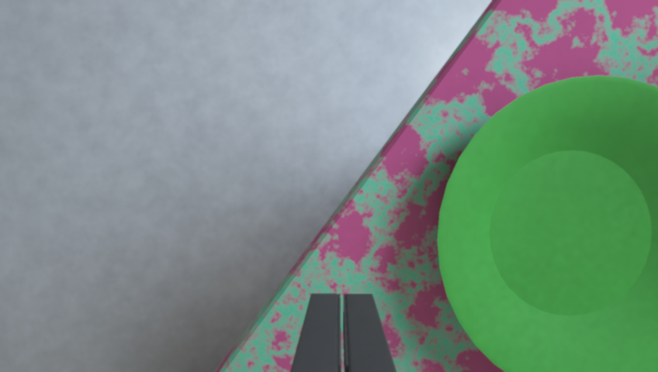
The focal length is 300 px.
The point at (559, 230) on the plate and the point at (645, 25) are 5.3 inches apart.
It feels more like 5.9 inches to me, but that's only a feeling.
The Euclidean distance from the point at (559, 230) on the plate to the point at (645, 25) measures 5.3 inches.
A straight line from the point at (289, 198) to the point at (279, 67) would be 14.4 inches long.
